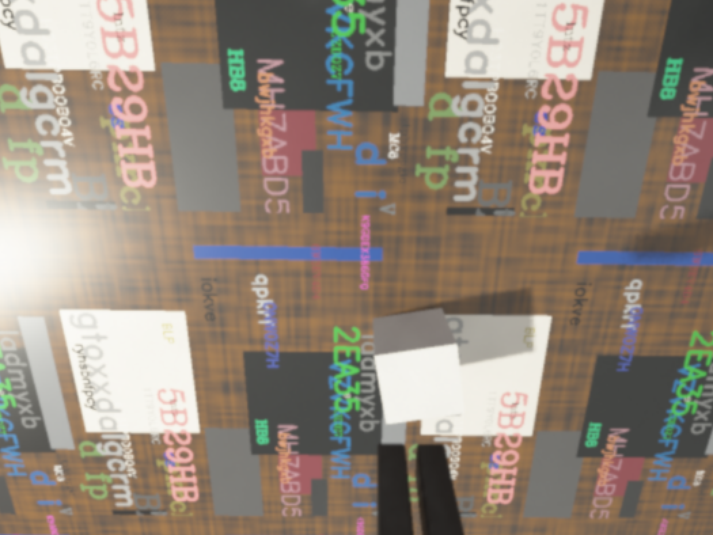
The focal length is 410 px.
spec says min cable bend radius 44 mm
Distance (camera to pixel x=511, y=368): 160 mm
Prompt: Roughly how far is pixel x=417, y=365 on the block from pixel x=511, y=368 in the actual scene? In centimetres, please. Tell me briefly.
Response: I get 5.2 cm.

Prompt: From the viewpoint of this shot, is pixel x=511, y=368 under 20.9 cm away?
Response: yes

